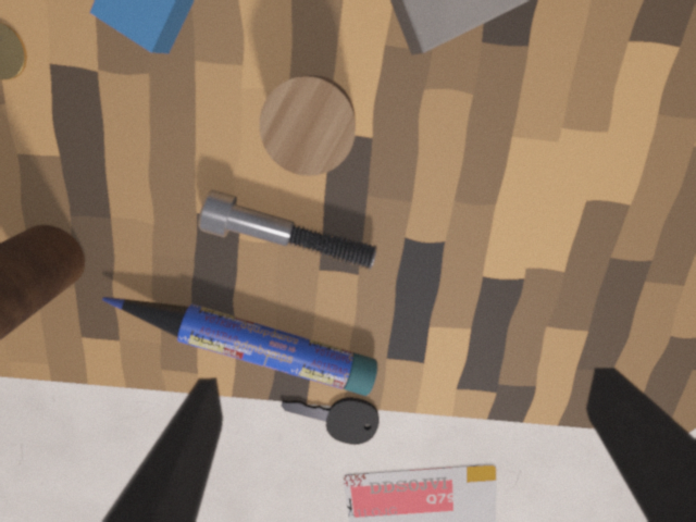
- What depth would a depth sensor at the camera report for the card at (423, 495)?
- Its depth is about 285 mm.
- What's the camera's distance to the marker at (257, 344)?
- 230 mm, roughly.
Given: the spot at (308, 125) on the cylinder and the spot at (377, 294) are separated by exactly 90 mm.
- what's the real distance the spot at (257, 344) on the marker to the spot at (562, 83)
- I get 168 mm.
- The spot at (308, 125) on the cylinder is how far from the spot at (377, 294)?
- It comes to 90 mm.
